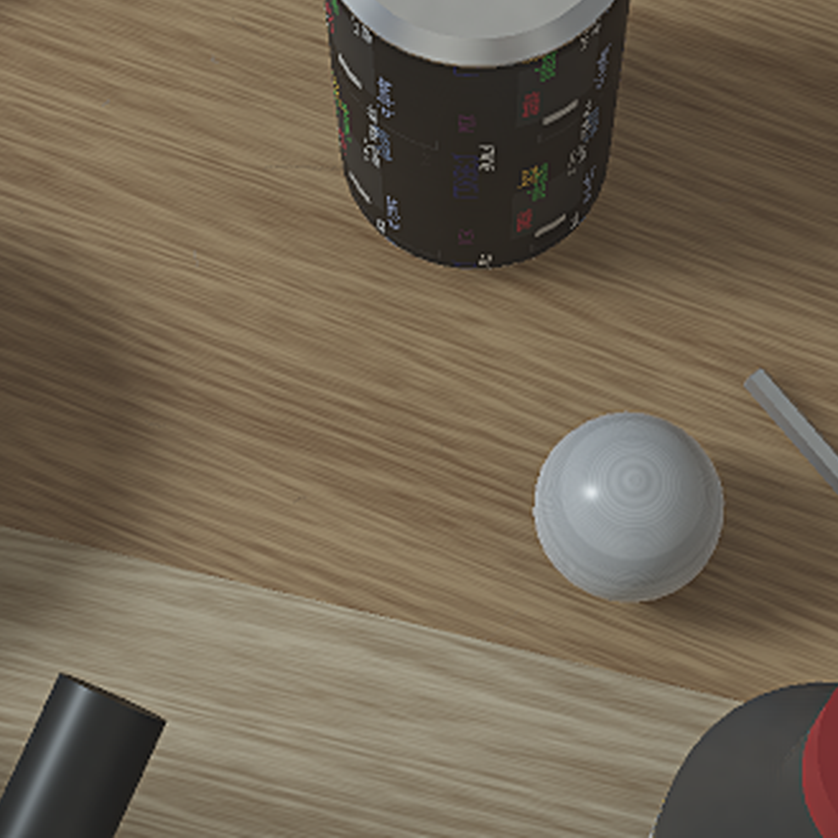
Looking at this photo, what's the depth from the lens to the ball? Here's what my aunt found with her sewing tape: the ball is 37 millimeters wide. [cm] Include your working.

Physical span = 3.7 cm (from the question)
Edges: (536, 508), (722, 508)
Span in pixels = 722 − 536 = 186 px
Focal length ≈ 2580 px
Depth = focal length × physical span ÷ span in pixels = 2580 × 3.7 ÷ 186 = 51.3 cm
